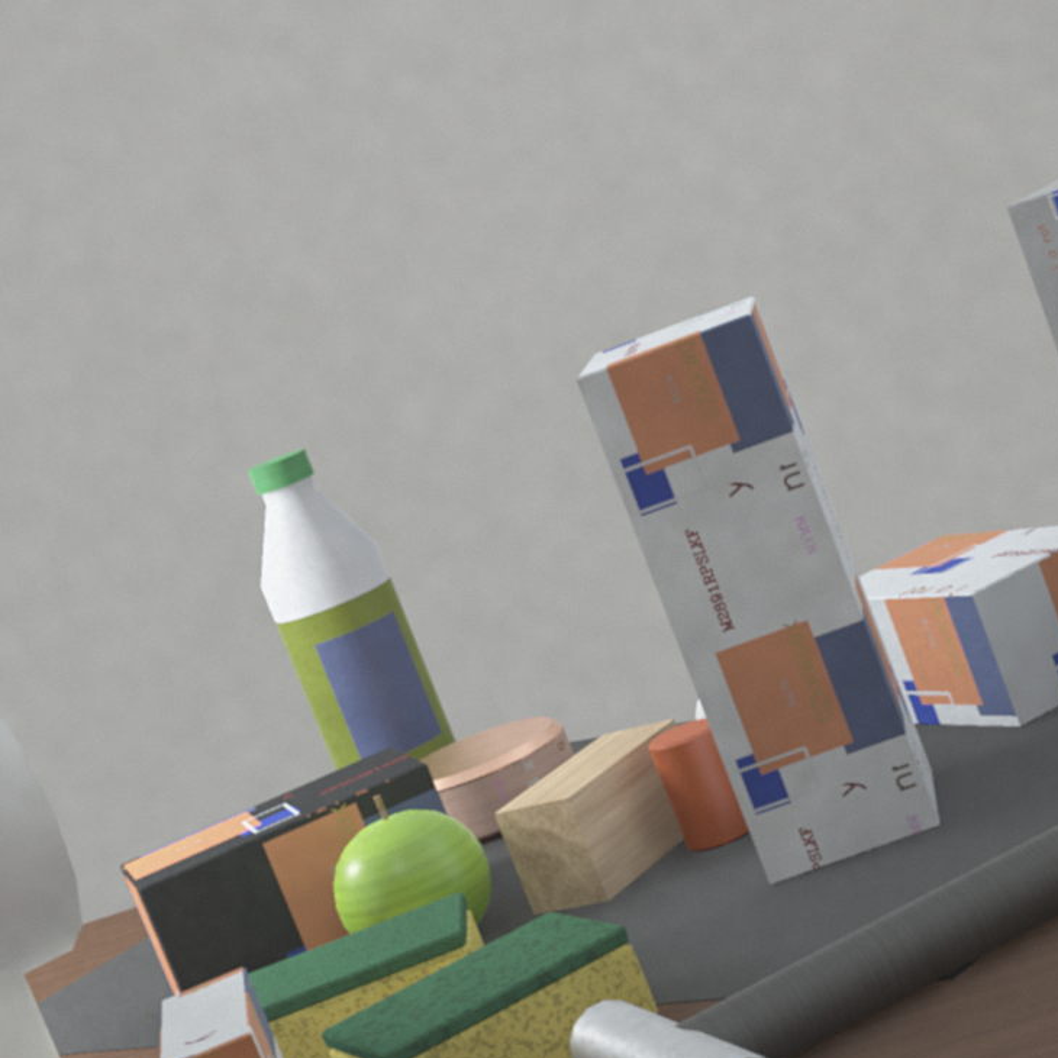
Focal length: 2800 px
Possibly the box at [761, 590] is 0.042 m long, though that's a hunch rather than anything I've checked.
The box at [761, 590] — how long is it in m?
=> 0.206 m
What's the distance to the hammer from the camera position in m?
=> 0.867 m
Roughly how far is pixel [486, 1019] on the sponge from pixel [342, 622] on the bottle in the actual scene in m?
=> 0.496 m
